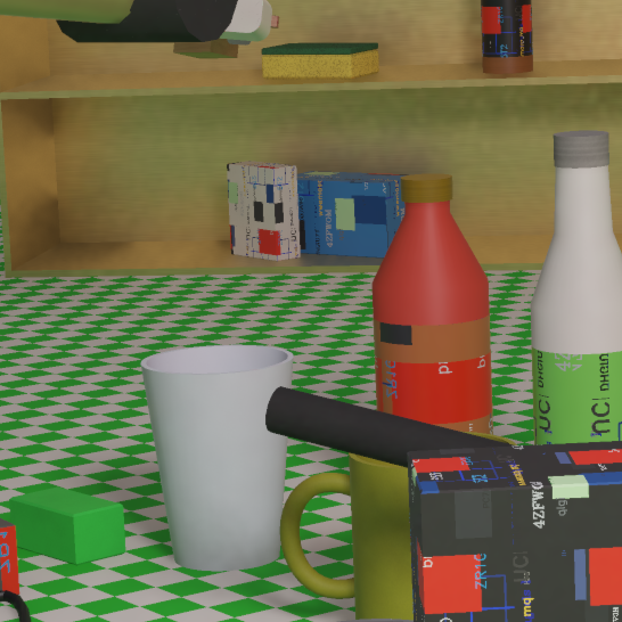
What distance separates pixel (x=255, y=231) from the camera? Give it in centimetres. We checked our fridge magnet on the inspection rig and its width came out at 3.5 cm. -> approximately 253.9 cm
